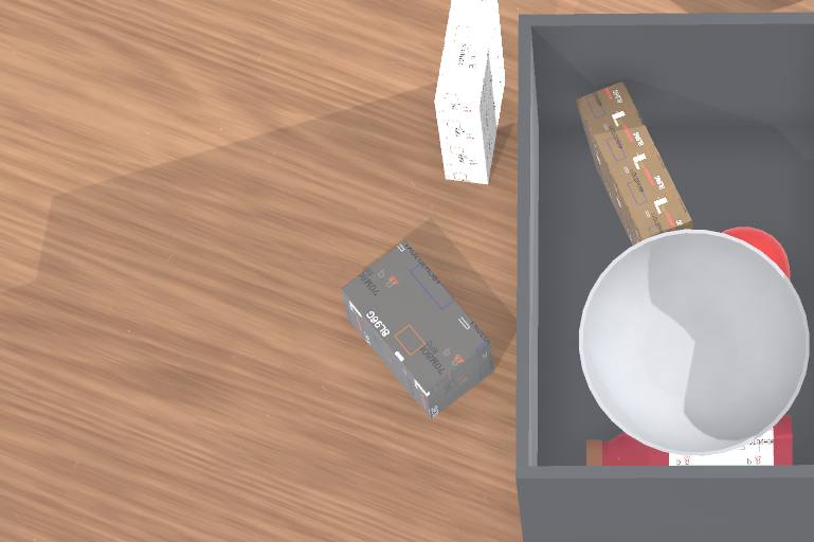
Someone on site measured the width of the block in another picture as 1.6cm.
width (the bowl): 18cm
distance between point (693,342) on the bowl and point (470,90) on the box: 27cm
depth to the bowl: 309cm
